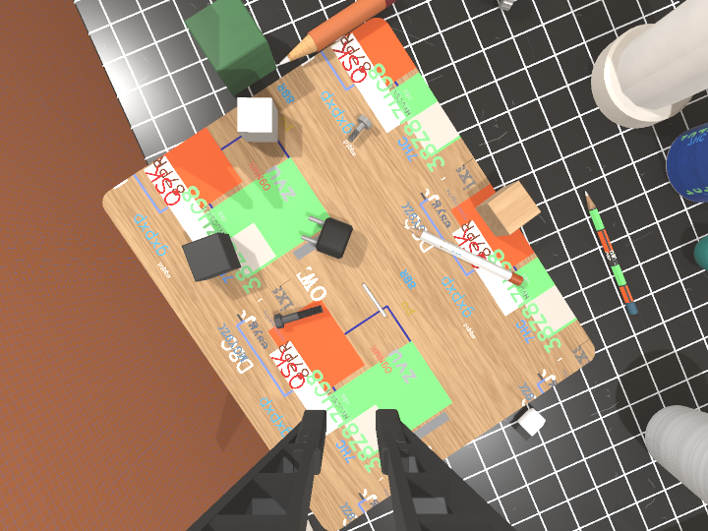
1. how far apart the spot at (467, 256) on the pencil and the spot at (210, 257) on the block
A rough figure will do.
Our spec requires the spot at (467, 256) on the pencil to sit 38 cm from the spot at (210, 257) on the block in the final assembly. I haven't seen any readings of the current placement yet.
23 cm
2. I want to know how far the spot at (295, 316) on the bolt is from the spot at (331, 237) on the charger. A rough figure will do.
8 cm
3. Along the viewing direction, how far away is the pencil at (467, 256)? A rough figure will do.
37 cm
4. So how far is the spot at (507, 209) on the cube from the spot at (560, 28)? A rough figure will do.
20 cm
